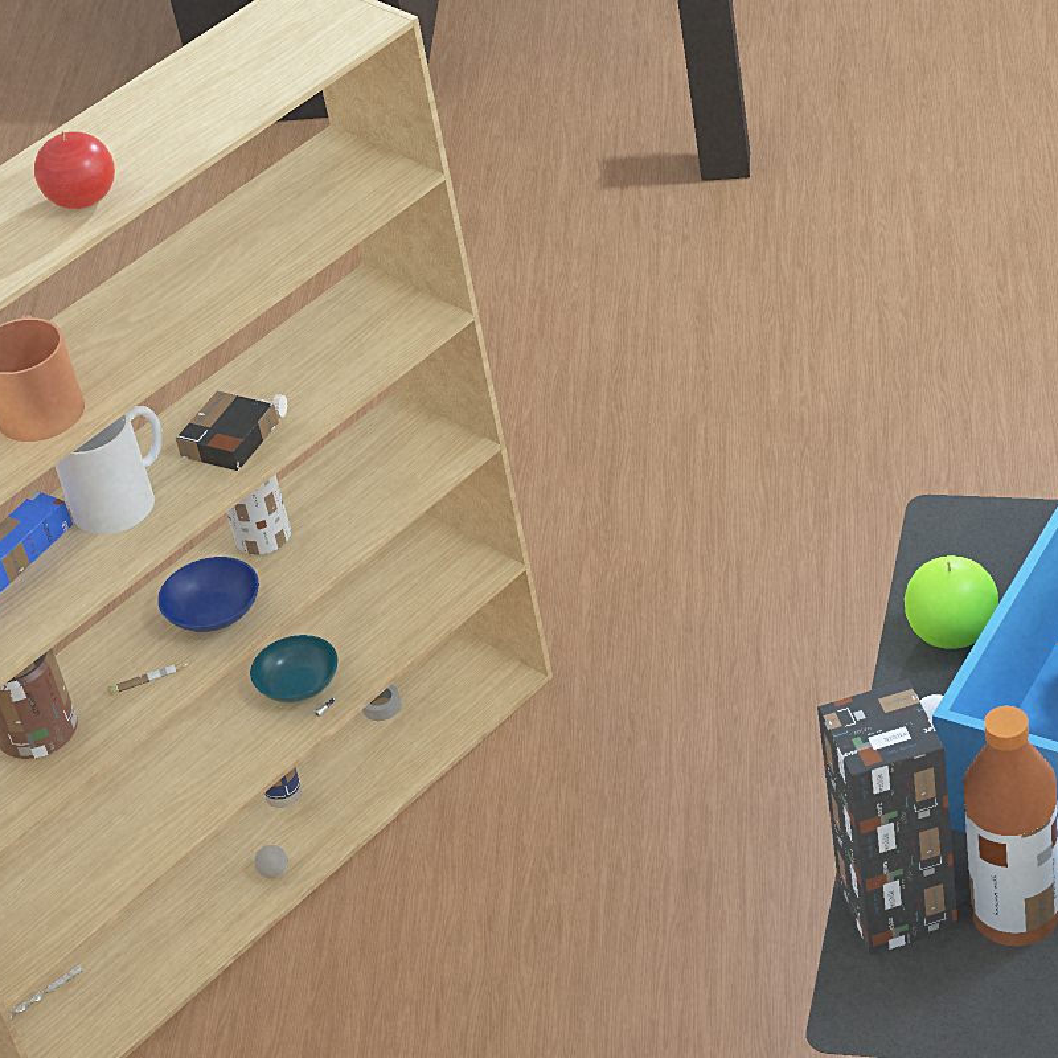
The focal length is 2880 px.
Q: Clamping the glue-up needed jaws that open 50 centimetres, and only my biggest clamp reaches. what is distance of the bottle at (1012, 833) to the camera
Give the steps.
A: Actual size ~ 6.3 cm
Edges: (967, 827), (1057, 823)
Size in pixels = sqrt((1057 - 967)**2 + (827 - 823)**2) = 90 px
Depth = focal length * actual size / size in pixels = 2880 * 6.3 / 90 = 201.6 cm
